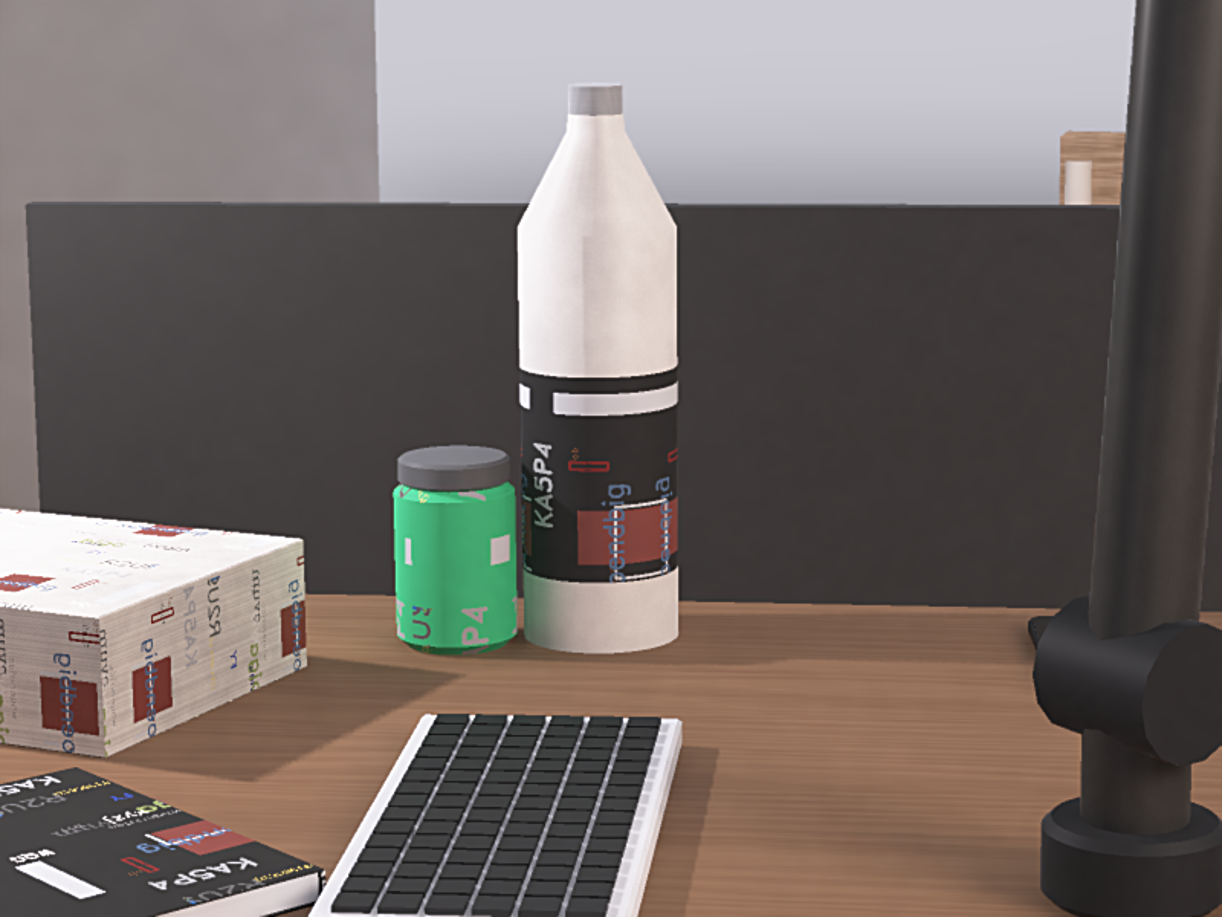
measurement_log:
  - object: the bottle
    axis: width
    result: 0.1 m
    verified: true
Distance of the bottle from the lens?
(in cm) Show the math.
Actual span = 10.0 cm (your figure)
Edges: (519, 368), (675, 366)
Span in pixels = sqrt((675 - 519)^2 + (368 - 366)^2) = 156 px
Focal length ≈ 2970 px
Depth = focal length * actual span / span in pixels = 2970 * 10.0 / 156 = 190.4 cm
